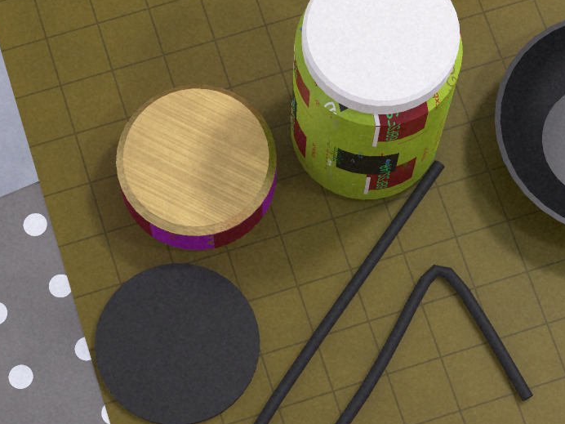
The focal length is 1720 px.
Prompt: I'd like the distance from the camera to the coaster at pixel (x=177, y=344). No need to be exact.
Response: It's about 91 centimetres away.

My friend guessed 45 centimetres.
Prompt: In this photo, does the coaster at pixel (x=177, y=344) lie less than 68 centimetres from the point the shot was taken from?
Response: Nope

